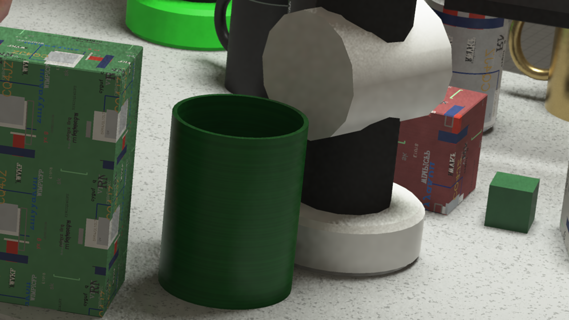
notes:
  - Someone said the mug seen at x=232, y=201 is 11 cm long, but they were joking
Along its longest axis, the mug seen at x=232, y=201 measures 14 cm.
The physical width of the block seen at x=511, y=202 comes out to 3 cm.
